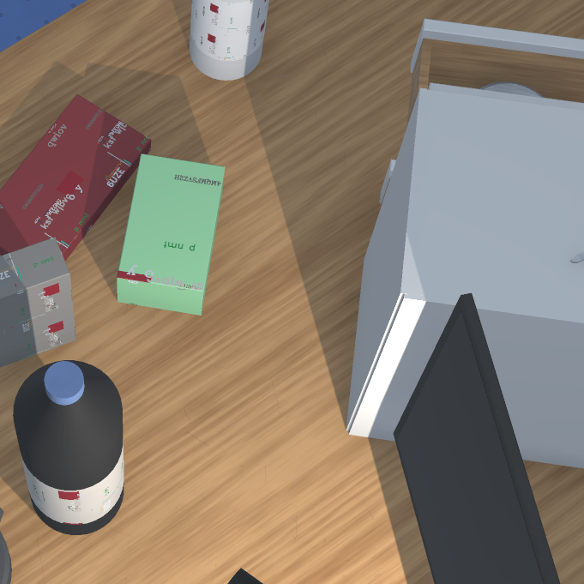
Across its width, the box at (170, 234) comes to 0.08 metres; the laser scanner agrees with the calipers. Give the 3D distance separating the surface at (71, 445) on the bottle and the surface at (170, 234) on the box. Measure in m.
0.32

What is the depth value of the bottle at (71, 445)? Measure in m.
1.23

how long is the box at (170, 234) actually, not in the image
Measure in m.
0.14

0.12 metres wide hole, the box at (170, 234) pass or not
Yes.

